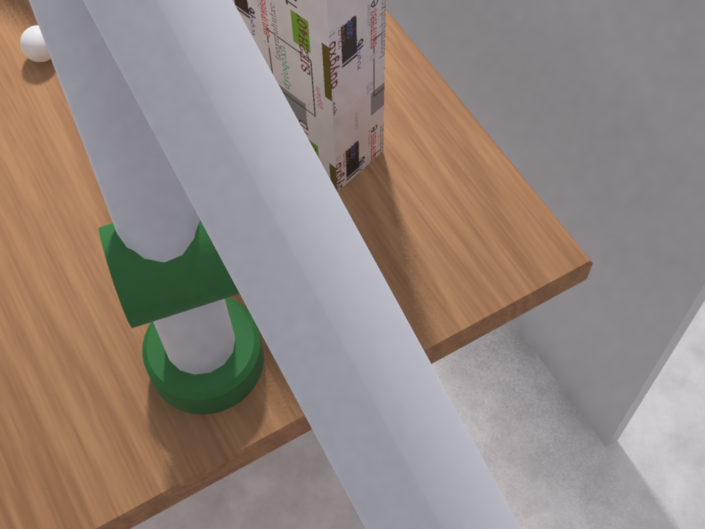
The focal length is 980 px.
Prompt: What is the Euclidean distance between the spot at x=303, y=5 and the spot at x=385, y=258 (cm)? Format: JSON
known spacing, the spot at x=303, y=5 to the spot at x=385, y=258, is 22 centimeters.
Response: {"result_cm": 22}

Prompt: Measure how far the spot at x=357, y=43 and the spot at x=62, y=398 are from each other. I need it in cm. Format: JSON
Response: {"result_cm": 34}

